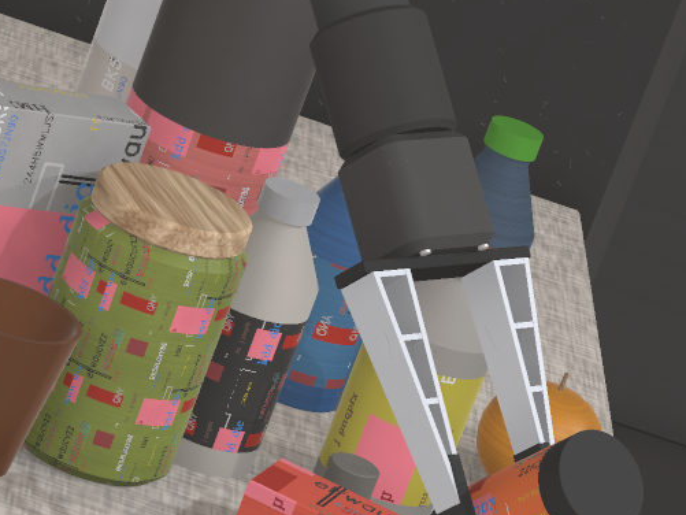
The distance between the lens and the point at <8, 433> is 2.27 m.
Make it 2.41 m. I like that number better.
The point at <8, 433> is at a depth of 2.27 m.
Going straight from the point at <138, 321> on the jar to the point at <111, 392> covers 0.04 m.
